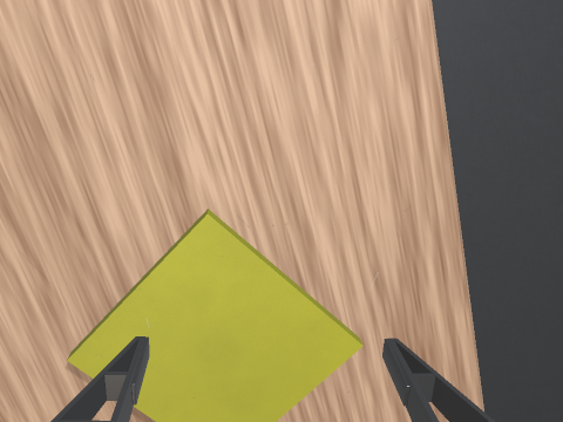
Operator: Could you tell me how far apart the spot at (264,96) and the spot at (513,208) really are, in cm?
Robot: About 99.9 cm, straight-line.
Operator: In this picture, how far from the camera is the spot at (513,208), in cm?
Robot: The camera is 109.3 cm from the spot at (513,208).
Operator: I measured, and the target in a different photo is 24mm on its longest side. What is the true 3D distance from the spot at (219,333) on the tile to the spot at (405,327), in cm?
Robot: Looks like 9.8 cm.
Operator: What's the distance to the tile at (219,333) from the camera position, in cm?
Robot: About 25 cm.
